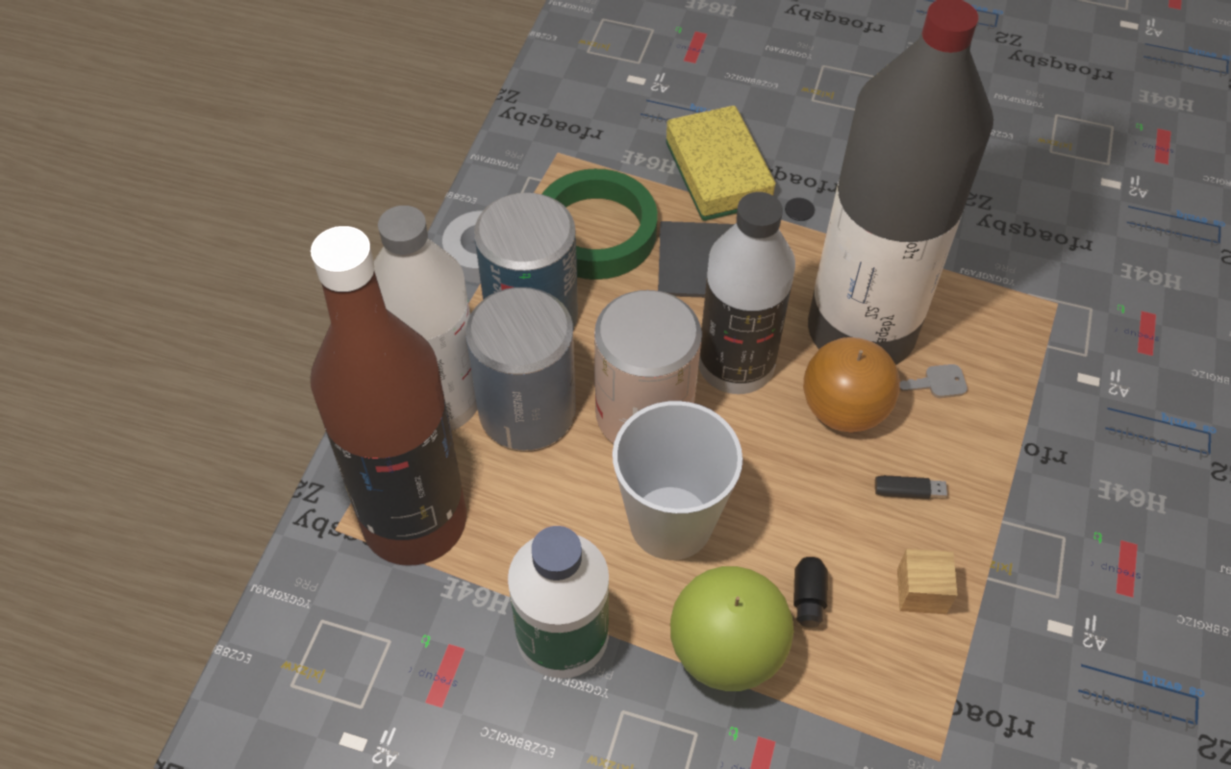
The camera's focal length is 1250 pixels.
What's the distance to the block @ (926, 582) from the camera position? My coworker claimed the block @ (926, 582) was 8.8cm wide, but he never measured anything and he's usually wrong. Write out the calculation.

True size ≈ 3.8 cm
Edge pixels: (897, 581), (955, 581)
Apparent size = 955 - 897 = 58 px
Depth = focal length × true size / apparent size = 1250 × 3.8 / 58 = 81.9 cm
